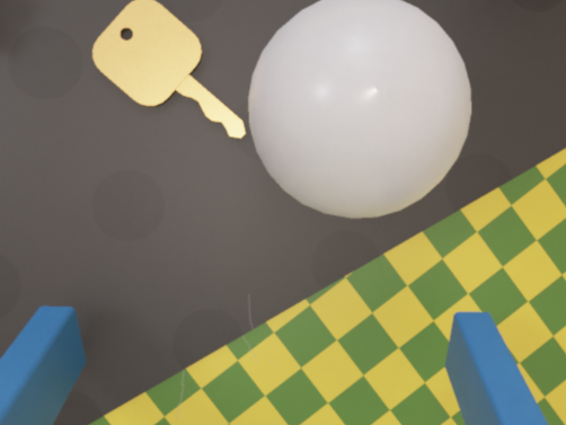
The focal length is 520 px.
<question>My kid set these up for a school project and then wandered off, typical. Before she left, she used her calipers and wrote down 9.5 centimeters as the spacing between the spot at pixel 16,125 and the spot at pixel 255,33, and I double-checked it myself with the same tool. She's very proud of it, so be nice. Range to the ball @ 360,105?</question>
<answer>Measured from the camera, the ball @ 360,105 is 12.9 centimeters away.</answer>
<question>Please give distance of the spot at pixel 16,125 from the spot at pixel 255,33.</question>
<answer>A string stretched from the spot at pixel 16,125 to the spot at pixel 255,33 would measure 9.5 centimeters.</answer>
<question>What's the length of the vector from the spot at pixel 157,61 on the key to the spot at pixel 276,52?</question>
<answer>The spot at pixel 157,61 on the key and the spot at pixel 276,52 are 6.7 centimeters apart.</answer>
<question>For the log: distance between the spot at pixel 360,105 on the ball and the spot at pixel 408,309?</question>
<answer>The straight-line distance between the spot at pixel 360,105 on the ball and the spot at pixel 408,309 is 10.1 centimeters.</answer>
